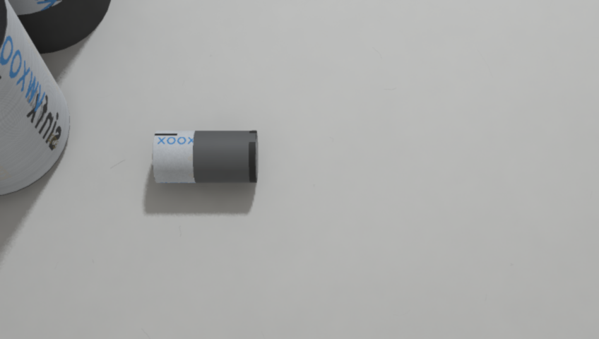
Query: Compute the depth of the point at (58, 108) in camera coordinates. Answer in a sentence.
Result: The point at (58, 108) has a depth from the camera of 406 mm.
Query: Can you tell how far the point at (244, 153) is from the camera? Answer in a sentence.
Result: The camera is separated from the point at (244, 153) by 399 mm.
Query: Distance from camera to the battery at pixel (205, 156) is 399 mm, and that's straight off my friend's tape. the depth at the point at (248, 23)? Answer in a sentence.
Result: The point at (248, 23) is at a depth of 454 mm.
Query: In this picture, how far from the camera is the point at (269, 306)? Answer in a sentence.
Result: The distance from the camera to the point at (269, 306) is 399 mm.
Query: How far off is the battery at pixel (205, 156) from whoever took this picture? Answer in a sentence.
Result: The depth of the battery at pixel (205, 156) is 399 mm.
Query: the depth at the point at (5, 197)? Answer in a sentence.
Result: The camera depth at the point at (5, 197) is 417 mm.
